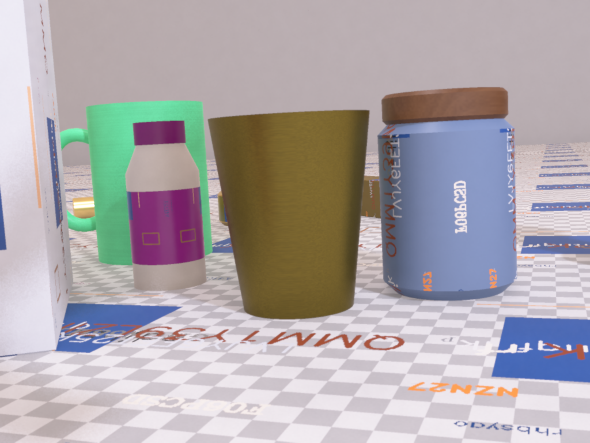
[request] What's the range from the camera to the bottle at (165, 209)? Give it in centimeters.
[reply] The camera is 40.6 cm from the bottle at (165, 209).
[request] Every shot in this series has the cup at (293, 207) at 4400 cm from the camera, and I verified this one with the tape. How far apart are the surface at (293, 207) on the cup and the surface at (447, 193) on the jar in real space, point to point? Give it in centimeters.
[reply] About 7.6 cm.
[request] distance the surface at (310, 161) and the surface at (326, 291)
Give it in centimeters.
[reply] My estimate is 6.1 cm.
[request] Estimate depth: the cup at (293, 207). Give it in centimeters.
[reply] That 4400 cm doesn't fit this picture. I'd estimate 31.7 cm.
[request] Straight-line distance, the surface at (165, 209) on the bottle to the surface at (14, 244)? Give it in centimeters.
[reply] About 12.3 cm.
